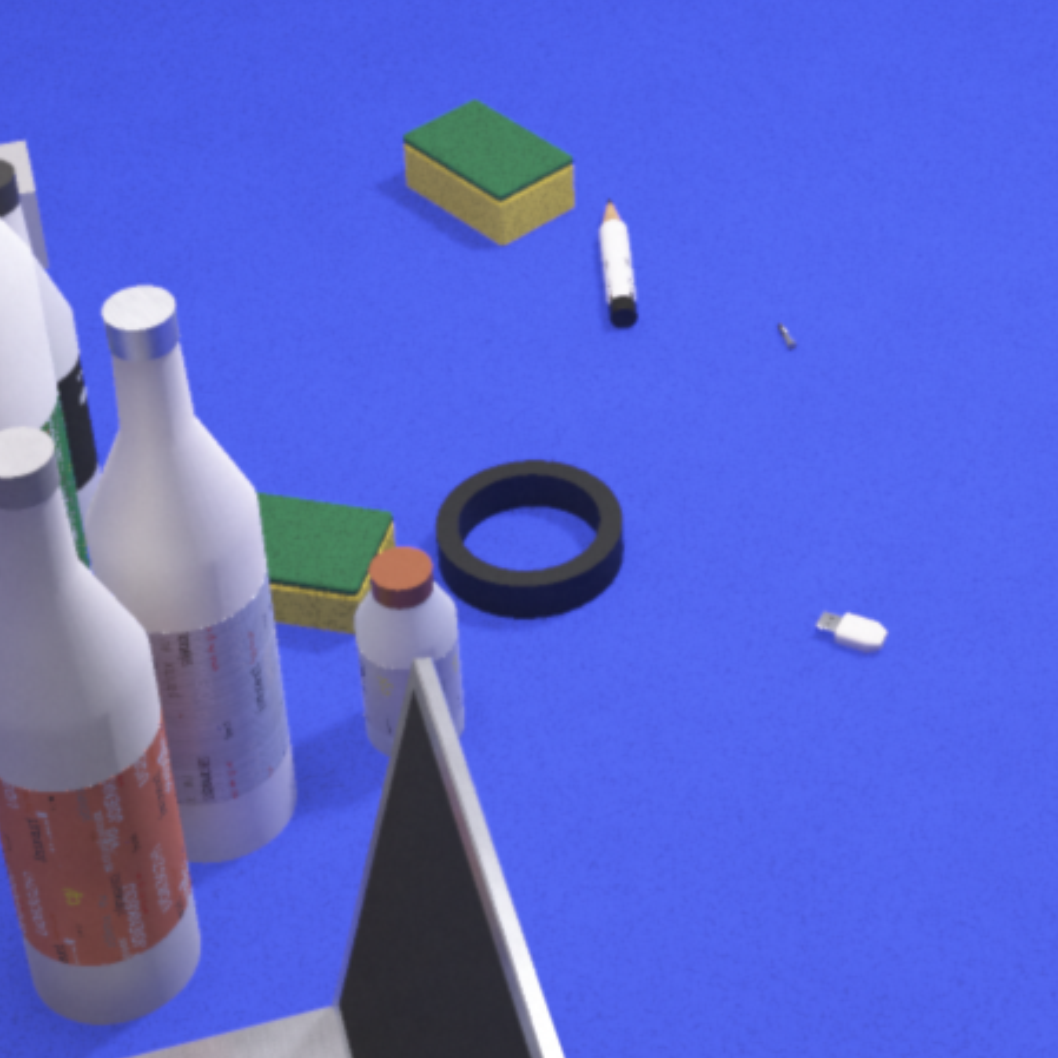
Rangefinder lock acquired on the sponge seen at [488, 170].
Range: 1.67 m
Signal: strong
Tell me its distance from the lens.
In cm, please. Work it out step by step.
Distance from the camera: about 167.0 cm (as stated)
So the depth is 167.0 cm.
